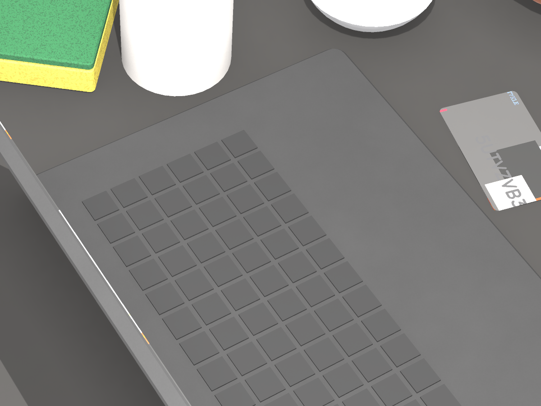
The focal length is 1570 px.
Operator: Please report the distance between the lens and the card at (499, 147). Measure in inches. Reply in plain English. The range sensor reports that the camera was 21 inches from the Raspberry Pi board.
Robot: Measured from the camera, the card at (499, 147) is 38.4 inches away.
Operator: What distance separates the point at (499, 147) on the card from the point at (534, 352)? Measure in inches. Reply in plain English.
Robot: A string stretched from the point at (499, 147) on the card to the point at (534, 352) would measure 6.2 inches.
